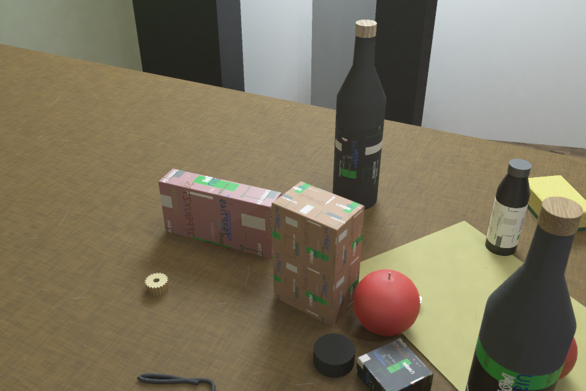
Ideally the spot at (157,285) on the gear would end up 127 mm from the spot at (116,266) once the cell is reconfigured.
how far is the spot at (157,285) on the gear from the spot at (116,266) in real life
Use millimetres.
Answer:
95 mm
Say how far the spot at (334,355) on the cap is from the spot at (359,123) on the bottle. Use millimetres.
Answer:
361 mm
